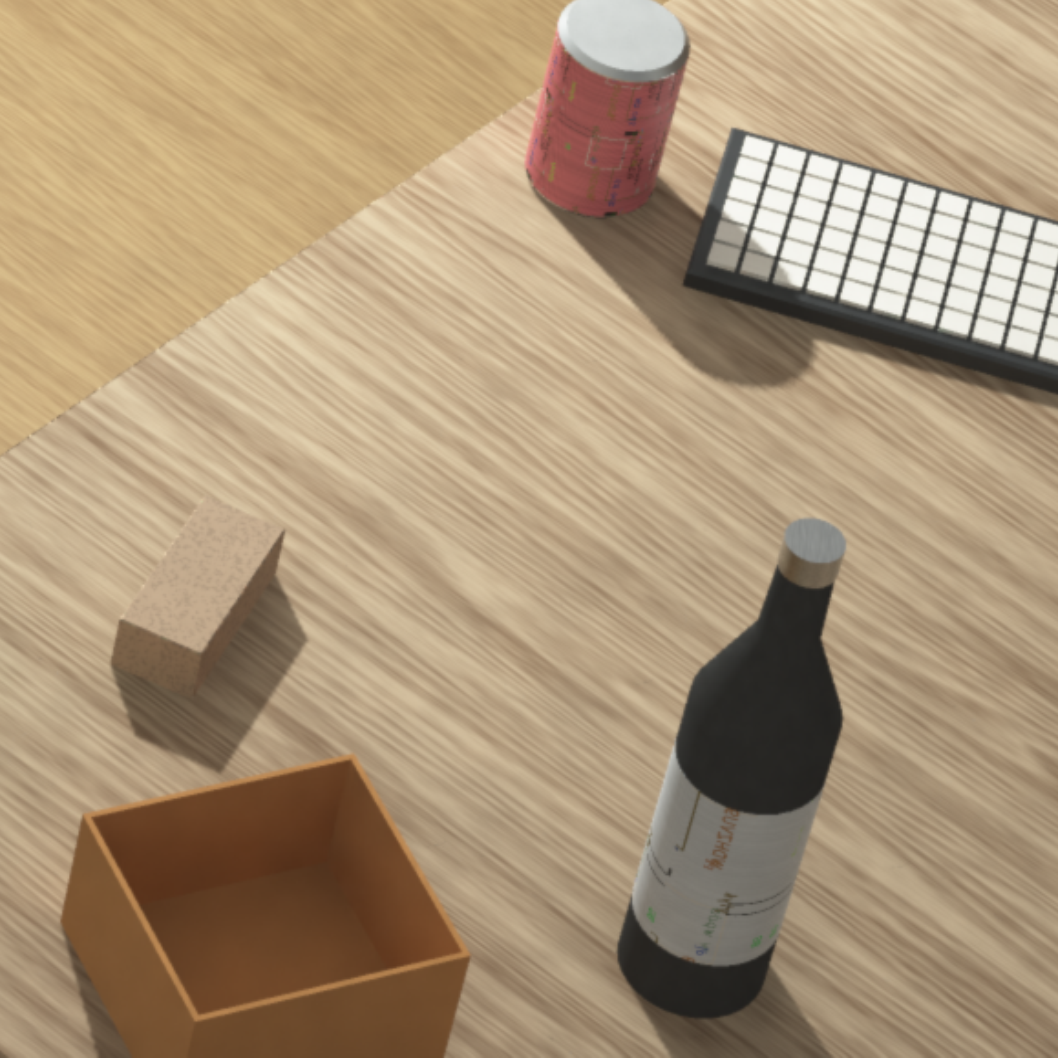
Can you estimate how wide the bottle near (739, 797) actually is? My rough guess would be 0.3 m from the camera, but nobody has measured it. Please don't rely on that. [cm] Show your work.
Distance from the camera ≈ 351.4 cm
Opposite edges: (675, 746), (823, 788)
Size in pixels = √((823 − 675)² + (788 − 746)²) = 154 px
Focal length ≈ 7260 px
True size = distance from the camera × size in pixels / focal length = 351.4 × 154 / 7260 = 7.5 cm
